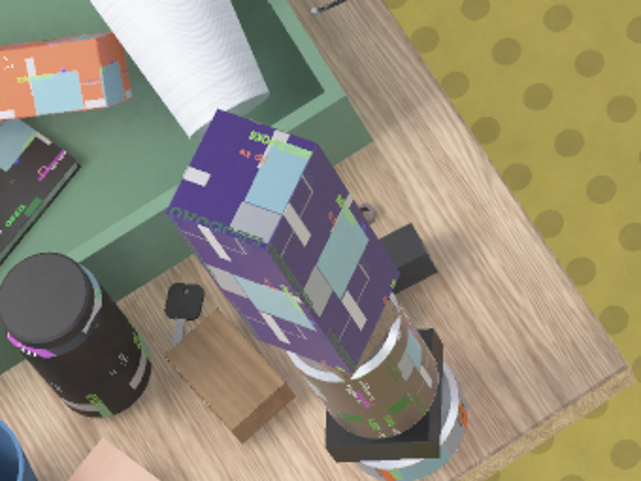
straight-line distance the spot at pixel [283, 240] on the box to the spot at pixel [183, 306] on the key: 0.44 metres.
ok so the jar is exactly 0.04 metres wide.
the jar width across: 0.04 metres.
